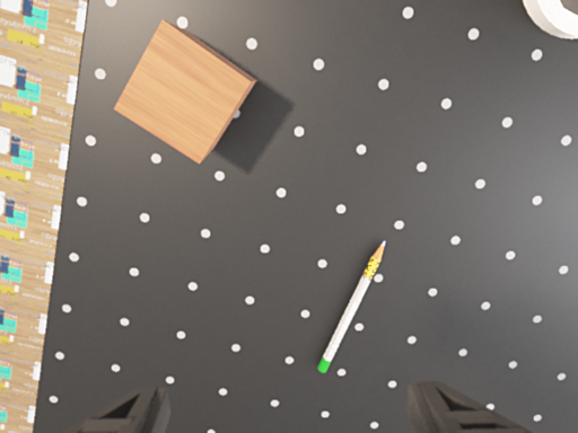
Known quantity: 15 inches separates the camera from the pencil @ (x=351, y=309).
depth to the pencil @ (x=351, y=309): 15 inches
